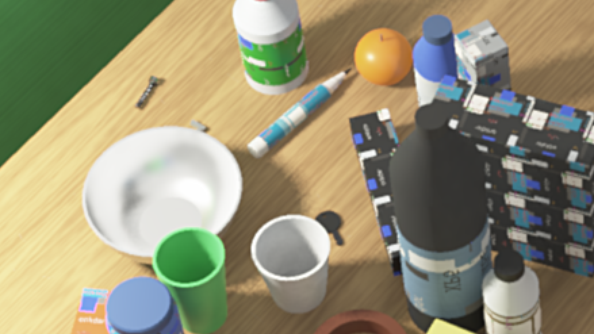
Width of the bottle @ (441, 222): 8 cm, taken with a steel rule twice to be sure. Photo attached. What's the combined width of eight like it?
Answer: 64 cm.
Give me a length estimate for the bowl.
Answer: 15 cm.
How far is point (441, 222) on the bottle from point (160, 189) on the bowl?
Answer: 39 cm.
